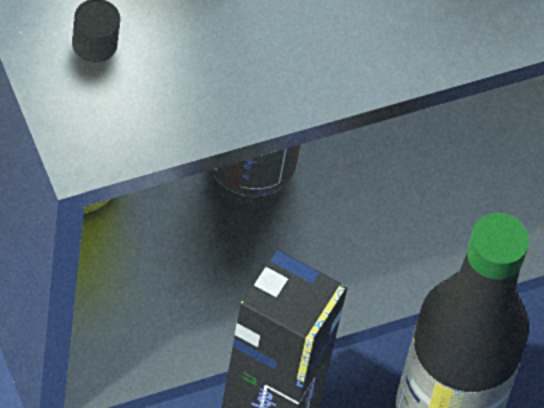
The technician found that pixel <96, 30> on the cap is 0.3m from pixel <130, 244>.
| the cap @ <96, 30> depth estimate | 1.9m |
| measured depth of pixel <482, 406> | 2m |
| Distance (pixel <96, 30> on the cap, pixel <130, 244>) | 0.3m |
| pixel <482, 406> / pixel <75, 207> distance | 0.3m |
